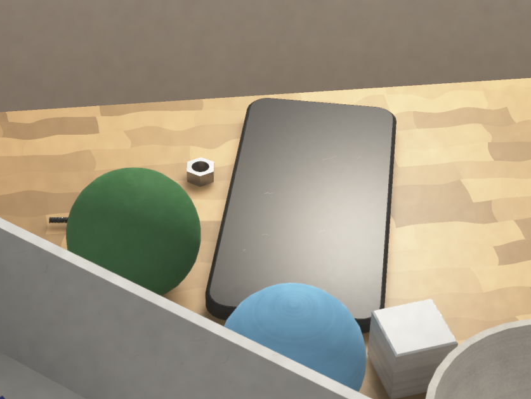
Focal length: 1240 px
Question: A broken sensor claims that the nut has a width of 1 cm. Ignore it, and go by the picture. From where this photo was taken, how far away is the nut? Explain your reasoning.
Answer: Physical span ≈ 1.3 cm
Edge pixels: (186, 172), (213, 172)
Apparent span = 213 − 186 = 27 px
Distance from the camera = focal length × physical span / apparent span = 1240 × 1.3 / 27 = 59.7 cm
